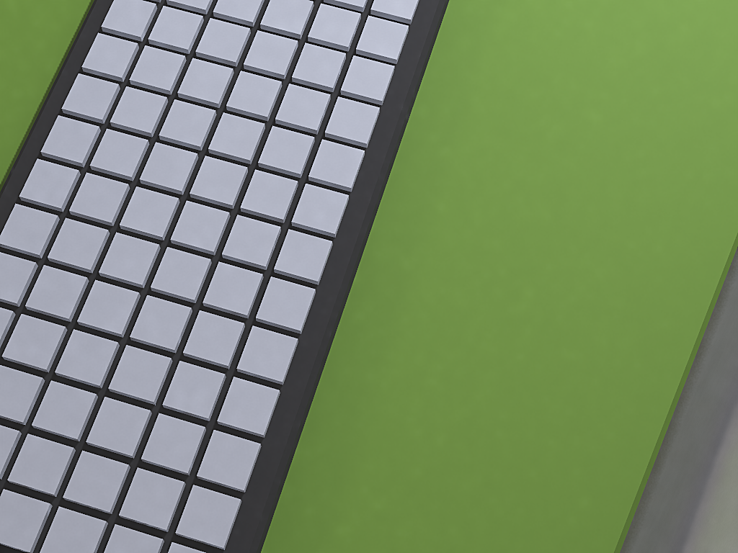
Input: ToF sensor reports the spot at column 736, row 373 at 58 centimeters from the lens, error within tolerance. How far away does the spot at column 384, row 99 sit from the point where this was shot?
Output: Depth: 56.8 centimeters.
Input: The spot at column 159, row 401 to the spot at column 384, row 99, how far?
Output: 18 centimeters
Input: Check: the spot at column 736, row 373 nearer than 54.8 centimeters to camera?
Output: no
